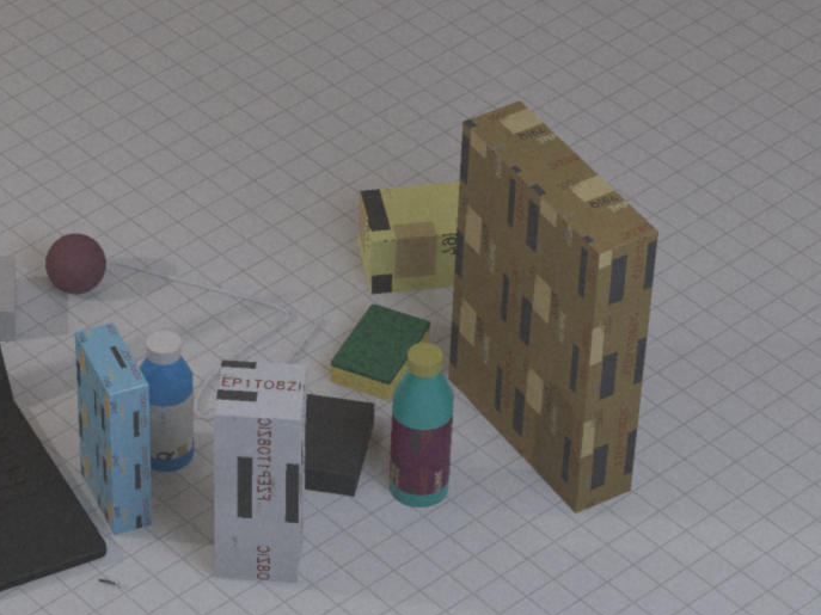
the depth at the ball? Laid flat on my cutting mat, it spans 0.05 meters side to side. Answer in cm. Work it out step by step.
Real size = 5.0 cm (your figure)
Edges: (54, 242), (96, 284)
Size in pixels = √((96 − 54)² + (284 − 242)²) = 59 px
Focal length ≈ 3460 px
Distance = focal length × real size / size in pixels = 3460 × 5.0 / 59 = 293.2 cm
